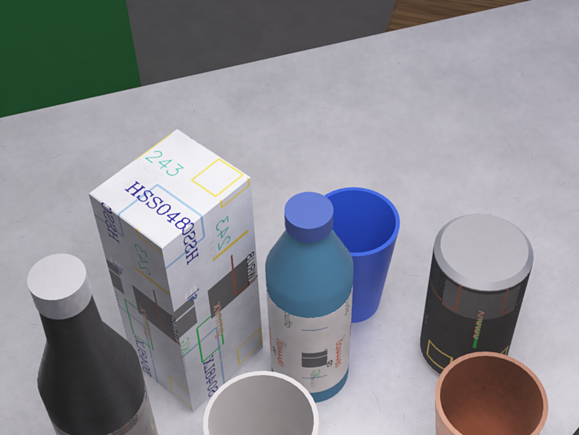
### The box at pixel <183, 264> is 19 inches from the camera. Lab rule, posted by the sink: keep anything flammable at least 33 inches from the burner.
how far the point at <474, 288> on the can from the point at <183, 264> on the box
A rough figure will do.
Roughly 6 inches

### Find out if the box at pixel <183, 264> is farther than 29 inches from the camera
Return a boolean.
False

